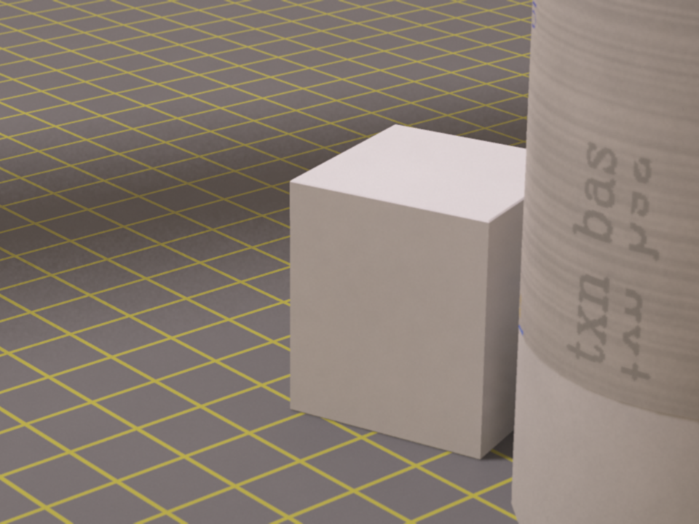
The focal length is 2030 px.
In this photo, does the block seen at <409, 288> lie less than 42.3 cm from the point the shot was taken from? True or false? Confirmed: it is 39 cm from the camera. true
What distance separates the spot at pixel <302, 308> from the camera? 40.5 cm from the camera.
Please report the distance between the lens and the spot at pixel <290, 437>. The depth is 40.3 cm.
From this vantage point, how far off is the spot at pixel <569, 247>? It's 33.7 cm away.
